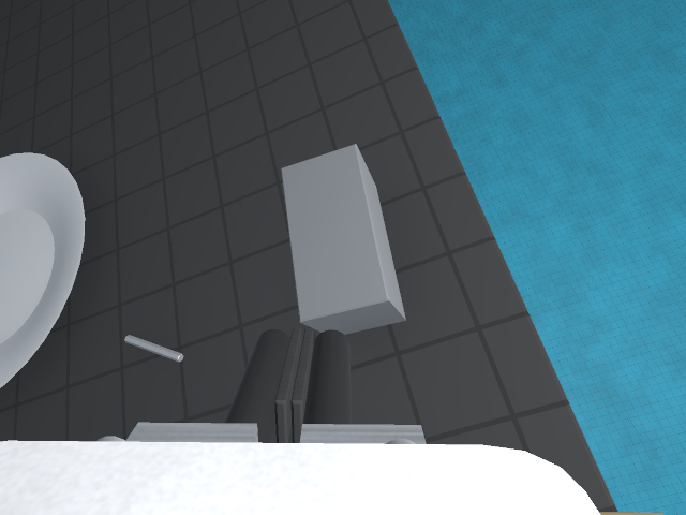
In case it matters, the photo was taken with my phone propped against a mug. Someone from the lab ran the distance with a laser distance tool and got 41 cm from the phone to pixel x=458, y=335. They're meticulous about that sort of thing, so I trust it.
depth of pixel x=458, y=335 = 41 cm
